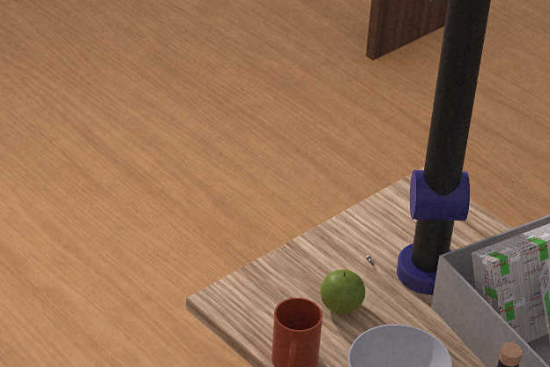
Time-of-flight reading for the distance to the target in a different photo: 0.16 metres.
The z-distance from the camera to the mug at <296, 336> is 2.25 metres.
